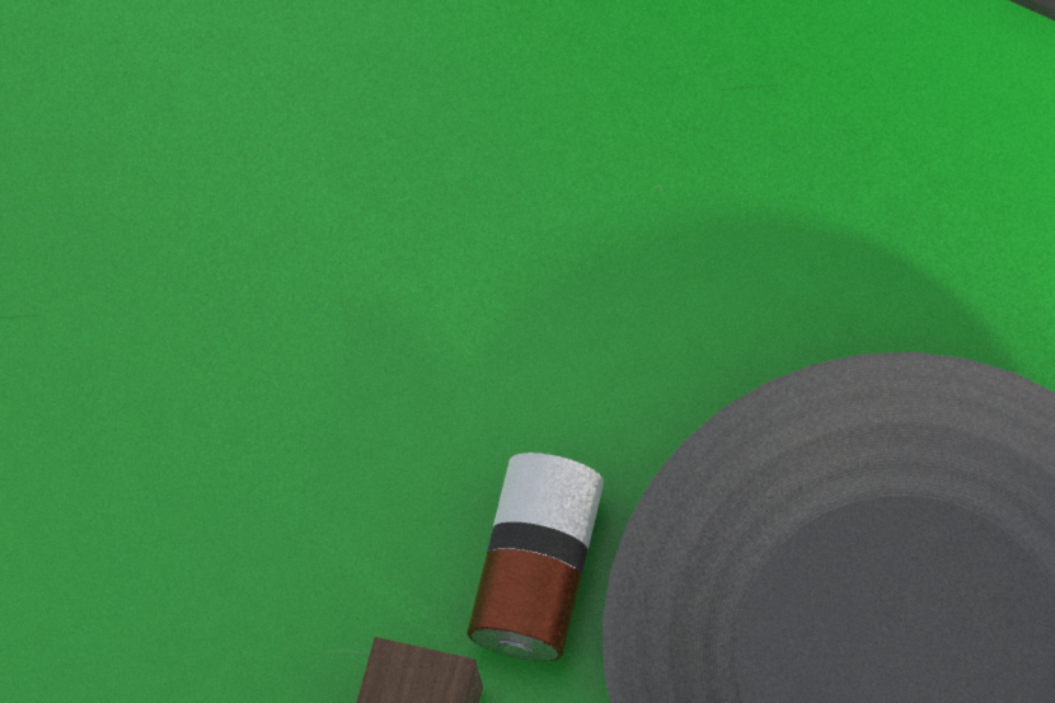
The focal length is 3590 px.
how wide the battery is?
I'd estimate 2.5 centimeters.

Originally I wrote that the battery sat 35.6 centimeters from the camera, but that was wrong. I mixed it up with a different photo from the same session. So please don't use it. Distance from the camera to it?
About 94.1 centimeters from the camera.

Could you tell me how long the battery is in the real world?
Around 5.5 centimeters long.

